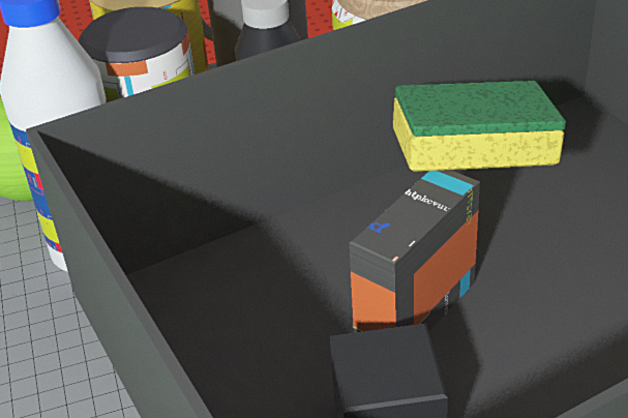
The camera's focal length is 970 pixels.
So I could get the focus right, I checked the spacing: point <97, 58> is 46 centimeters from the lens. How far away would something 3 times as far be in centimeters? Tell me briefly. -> It works out to 138 centimeters.
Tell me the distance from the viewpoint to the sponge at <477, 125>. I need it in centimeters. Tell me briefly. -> Relative to the camera, the sponge at <477, 125> sits at a depth of 41.5 centimeters.
